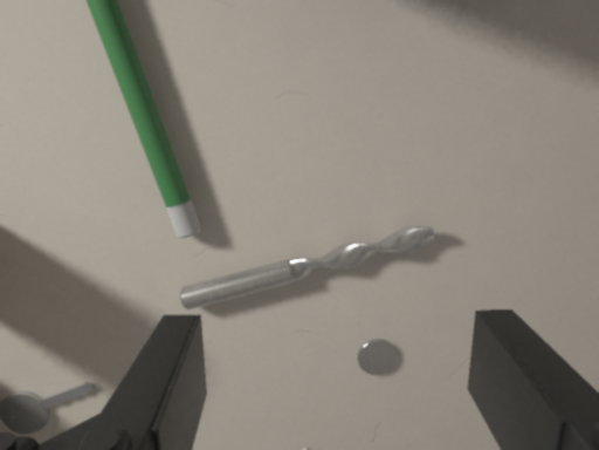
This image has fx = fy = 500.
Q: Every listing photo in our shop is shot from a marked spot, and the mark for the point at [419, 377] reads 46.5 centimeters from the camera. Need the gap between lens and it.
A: 46.5 centimeters
